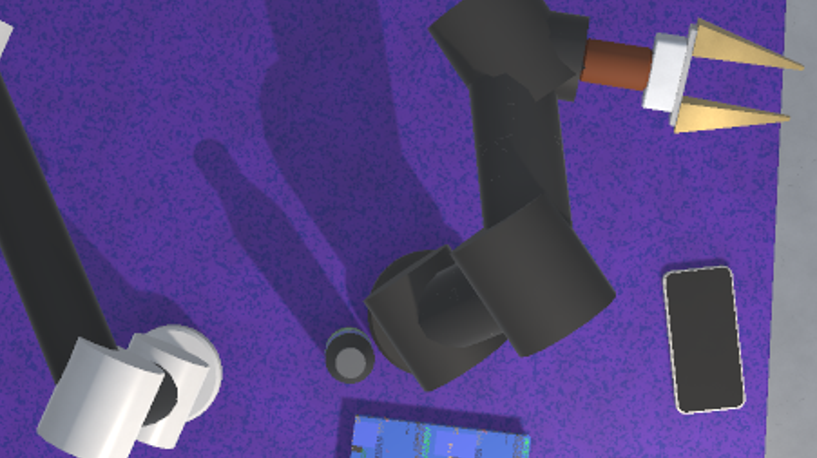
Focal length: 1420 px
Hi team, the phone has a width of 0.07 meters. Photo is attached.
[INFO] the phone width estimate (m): 0.07
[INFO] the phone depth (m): 1.4
